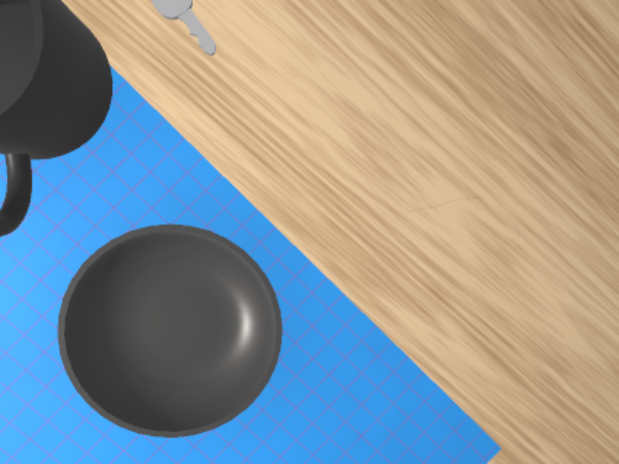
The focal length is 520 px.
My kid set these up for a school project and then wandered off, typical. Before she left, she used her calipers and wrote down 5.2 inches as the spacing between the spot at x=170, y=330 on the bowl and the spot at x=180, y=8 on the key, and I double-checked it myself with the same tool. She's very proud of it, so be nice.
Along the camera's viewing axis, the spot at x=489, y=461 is 9.4 inches out.
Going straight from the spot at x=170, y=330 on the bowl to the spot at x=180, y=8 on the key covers 5.2 inches.
